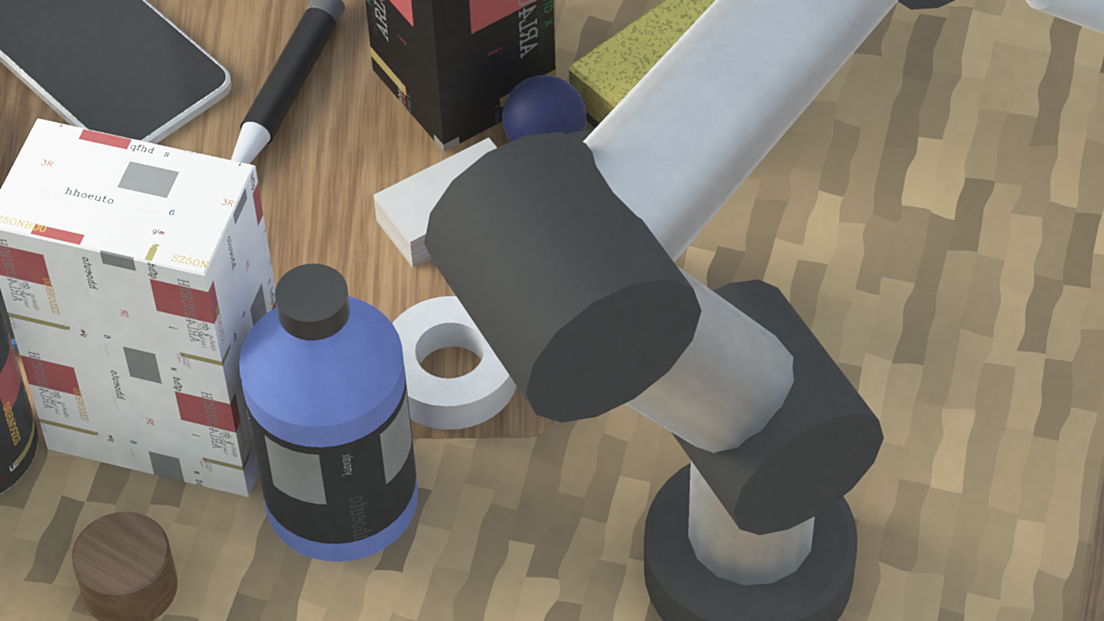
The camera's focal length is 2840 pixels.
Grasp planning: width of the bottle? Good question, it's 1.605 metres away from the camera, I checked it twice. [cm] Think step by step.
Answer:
Distance = 160.5 cm (from the question)
Edges: (249, 421), (408, 402)
Size in pixels = √((408 - 249)² + (421 - 402)²) = 160 px
Real size = distance × size in pixels / focal length = 160.5 × 160 / 2840 = 9.0 cm
